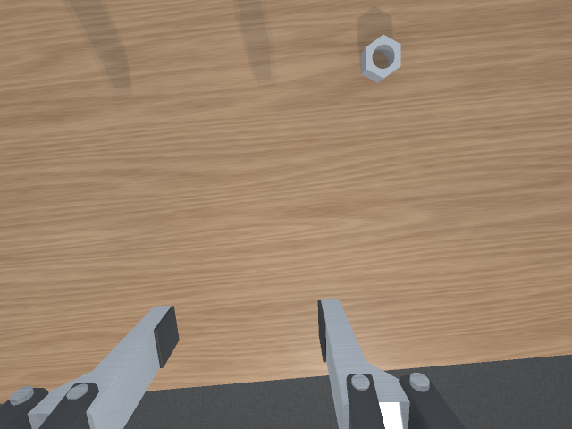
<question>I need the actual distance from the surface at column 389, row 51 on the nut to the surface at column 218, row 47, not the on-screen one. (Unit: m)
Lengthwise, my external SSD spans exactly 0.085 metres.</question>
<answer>0.098 metres</answer>
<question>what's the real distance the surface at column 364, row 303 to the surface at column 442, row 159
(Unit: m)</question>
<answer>0.108 metres</answer>
